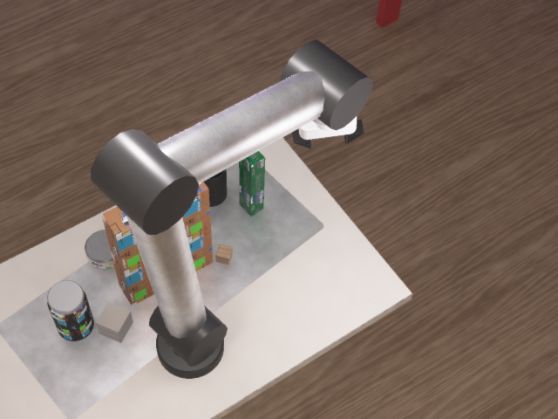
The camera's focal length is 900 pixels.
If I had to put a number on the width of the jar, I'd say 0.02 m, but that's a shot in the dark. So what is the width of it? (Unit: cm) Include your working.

Distance ~ 178.3 cm
Opposite edges: (52, 318), (88, 303)
Size in the image = sqrt((88 - 52)**2 + (318 - 303)**2) = 39 px
Actual size = distance * size in the image / focal length = 178.3 * 39 / 900 = 7.7 cm
